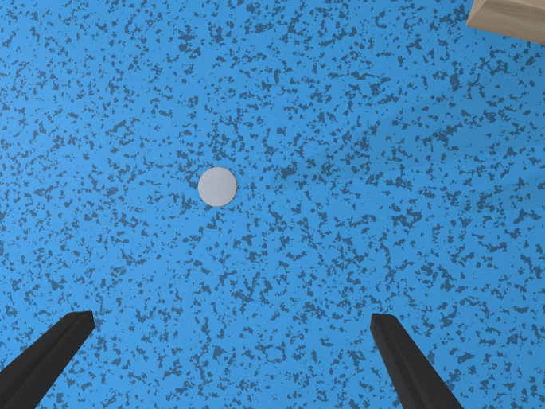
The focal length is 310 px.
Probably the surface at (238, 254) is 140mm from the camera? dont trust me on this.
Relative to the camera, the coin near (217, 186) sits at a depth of 165mm.
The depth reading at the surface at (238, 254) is 164mm.
